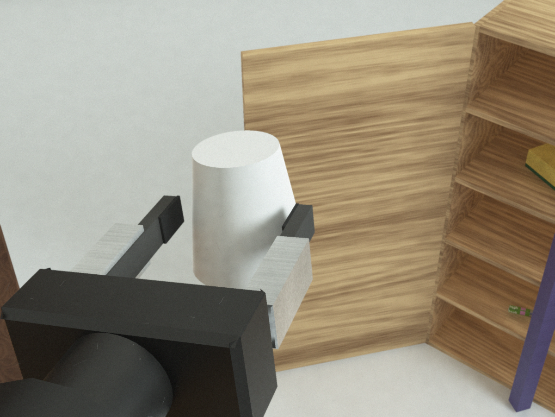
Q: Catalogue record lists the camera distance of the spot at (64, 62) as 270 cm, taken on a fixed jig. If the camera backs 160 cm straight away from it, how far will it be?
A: 430 cm
